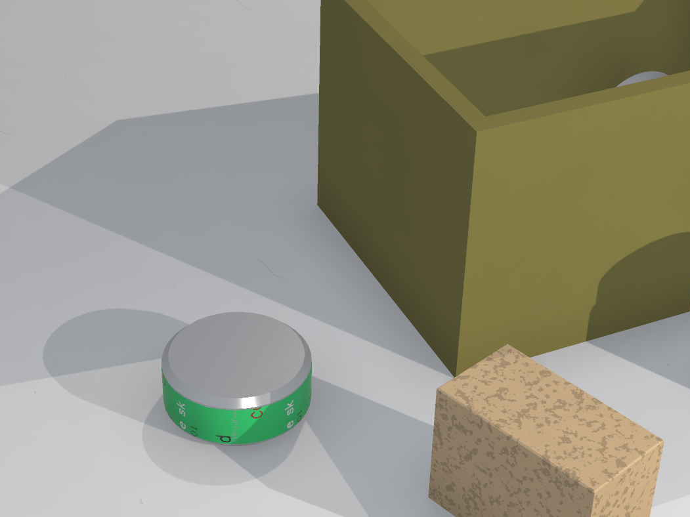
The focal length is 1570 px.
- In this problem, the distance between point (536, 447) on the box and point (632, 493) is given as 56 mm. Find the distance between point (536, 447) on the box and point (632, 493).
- 56 mm
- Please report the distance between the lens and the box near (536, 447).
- about 787 mm
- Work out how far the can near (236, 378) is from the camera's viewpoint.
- about 892 mm
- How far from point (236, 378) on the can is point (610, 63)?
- about 407 mm
